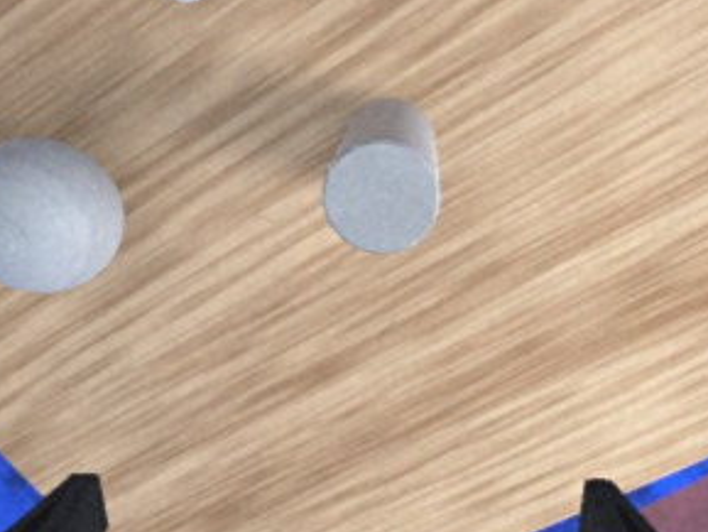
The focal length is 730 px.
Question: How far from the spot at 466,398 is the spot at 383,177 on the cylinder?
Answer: Straight line: 14.8cm.

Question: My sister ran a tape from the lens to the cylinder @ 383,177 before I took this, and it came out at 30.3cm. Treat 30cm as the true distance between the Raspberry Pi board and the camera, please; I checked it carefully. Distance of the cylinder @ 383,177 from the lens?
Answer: Based on your figure, 30.3cm.

